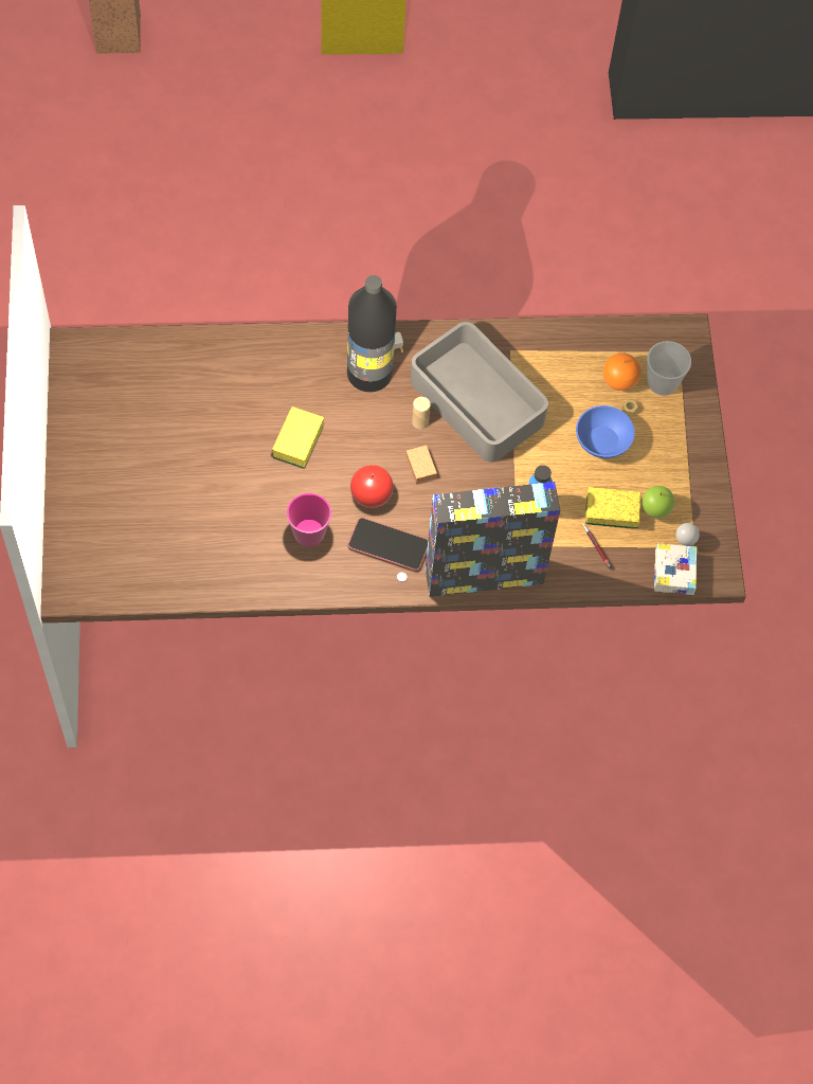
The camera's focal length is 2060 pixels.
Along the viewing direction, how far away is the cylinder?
3.85 m from the camera.
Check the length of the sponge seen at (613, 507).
Around 0.1 m, longest side.
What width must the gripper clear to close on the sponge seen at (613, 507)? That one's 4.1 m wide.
I think there's been a mix-up: it looks like 0.07 m, not 4.1 m.
